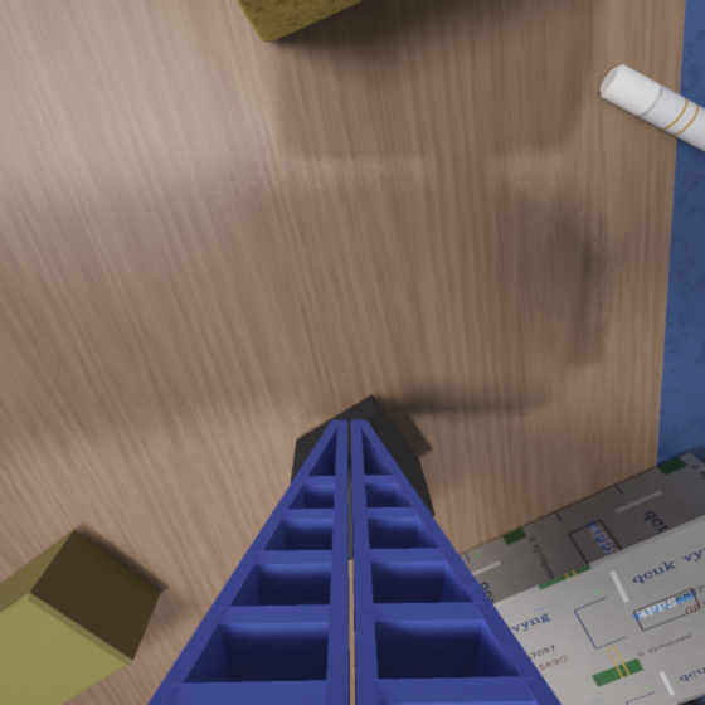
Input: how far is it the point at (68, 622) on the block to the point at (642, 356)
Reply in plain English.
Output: The Euclidean distance from the point at (68, 622) on the block to the point at (642, 356) measures 0.194 m.
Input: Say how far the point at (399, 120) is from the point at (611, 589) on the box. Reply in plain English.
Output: The point at (611, 589) on the box and the point at (399, 120) are 0.154 m apart.
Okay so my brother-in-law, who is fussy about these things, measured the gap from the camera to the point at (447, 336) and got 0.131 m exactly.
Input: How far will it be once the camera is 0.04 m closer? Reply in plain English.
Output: That would be 0.091 m.
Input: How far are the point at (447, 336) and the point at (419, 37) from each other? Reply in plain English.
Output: The direct distance between the point at (447, 336) and the point at (419, 37) works out to 0.074 m.
